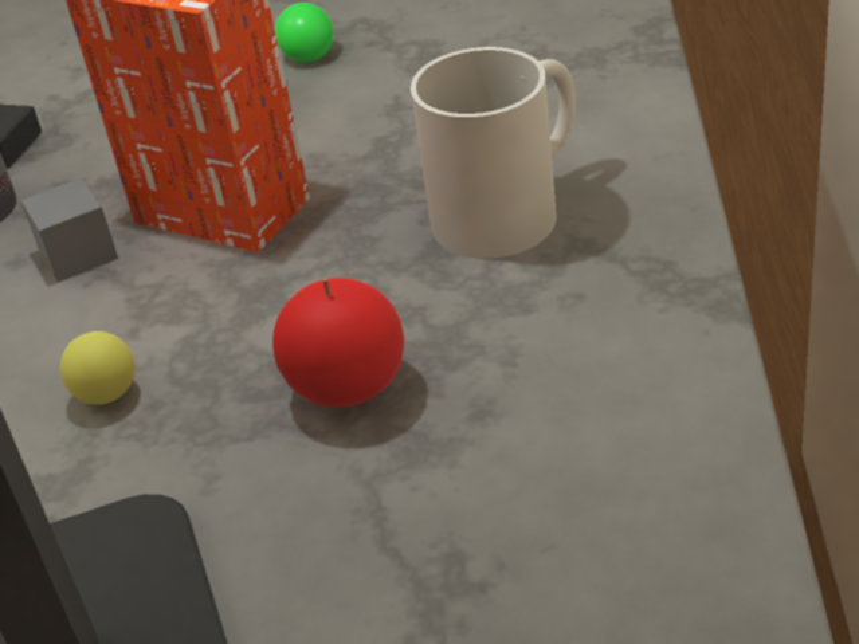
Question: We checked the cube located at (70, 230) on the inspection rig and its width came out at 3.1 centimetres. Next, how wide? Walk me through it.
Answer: Real size ~ 3.1 cm (from the question)
There's nothing to calculate: the width is 3.1 cm.
